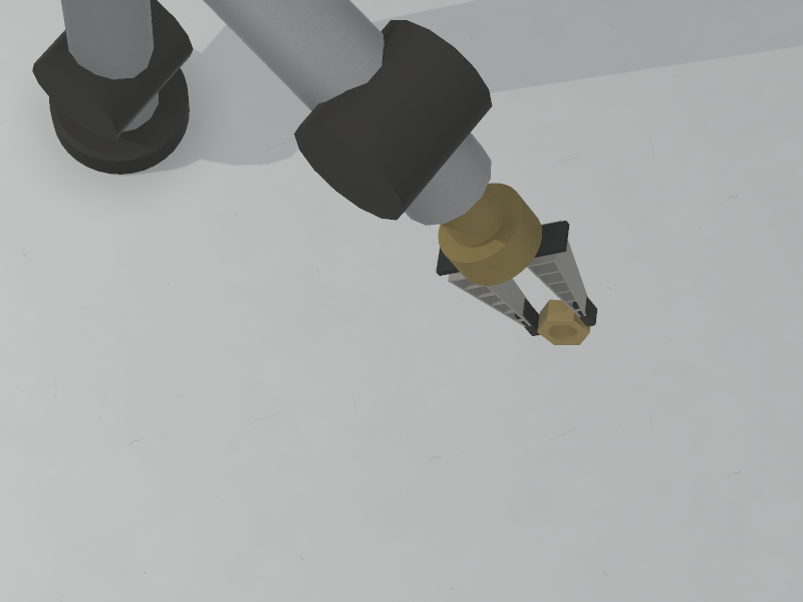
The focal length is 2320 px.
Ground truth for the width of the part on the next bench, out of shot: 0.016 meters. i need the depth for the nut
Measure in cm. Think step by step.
Physical size ~ 3.7 cm
Edges: (542, 309), (579, 344)
Size in pixels = sqrt((579 - 542)**2 + (344 - 309)**2) = 51 px
Depth = focal length * physical size / size in pixels = 2320 * 3.7 / 51 = 168.3 cm
